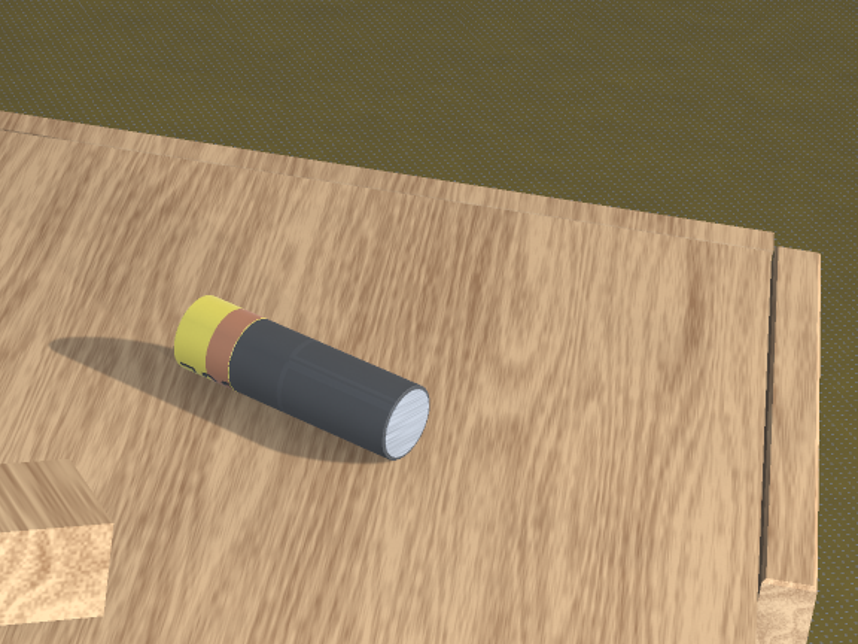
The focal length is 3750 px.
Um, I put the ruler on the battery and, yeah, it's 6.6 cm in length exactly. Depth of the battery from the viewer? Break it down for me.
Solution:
Actual size ≈ 6.6 cm (as stated)
Opposite edges: (179, 323), (423, 430)
Size in pixels = √((423 − 179)² + (430 − 323)²) = 266 px
Depth = focal length × actual size ÷ size in pixels = 3750 × 6.6 ÷ 266 = 93.0 cm
